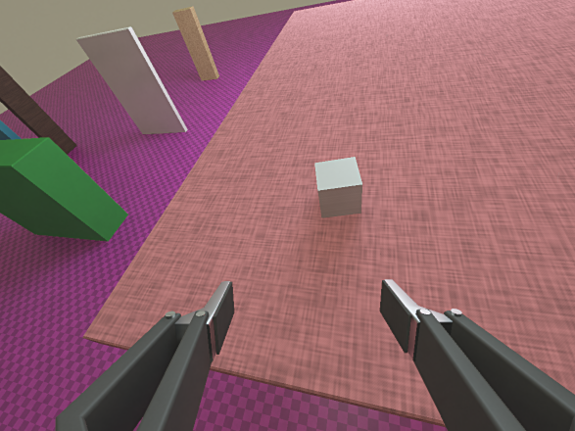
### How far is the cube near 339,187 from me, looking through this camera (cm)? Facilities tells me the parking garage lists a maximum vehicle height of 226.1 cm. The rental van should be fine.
29.9

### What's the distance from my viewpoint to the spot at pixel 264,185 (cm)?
40.5

